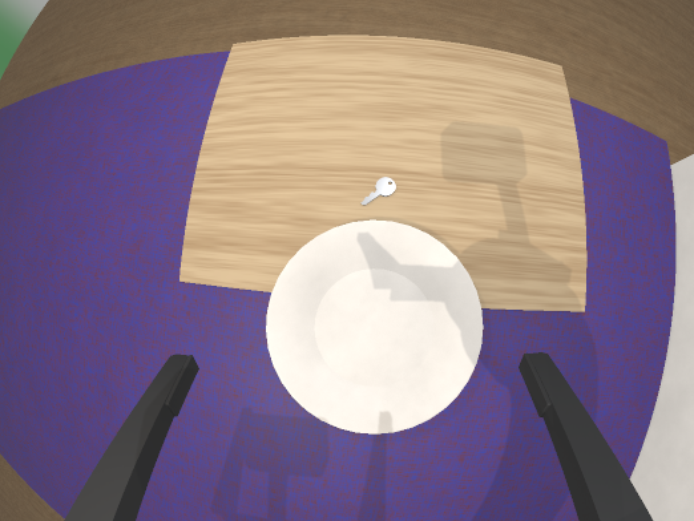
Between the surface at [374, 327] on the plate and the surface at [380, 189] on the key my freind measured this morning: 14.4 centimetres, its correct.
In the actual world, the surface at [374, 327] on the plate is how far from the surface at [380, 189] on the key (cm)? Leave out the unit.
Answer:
14.4
